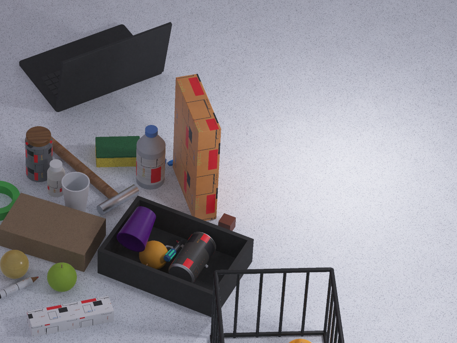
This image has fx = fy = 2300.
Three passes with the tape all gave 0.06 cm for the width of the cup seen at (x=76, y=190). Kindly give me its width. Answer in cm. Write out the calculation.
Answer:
0.06 cm can't be right, so I'll go by the picture.
Distance ≈ 534.9 cm
Endpoints: (62, 189), (87, 192)
Size in pixels = √((87 - 62)² + (192 - 189)²) = 25 px
True size = distance · size in pixels / focal length = 534.9 · 25 / 2300 = 5.8 cm
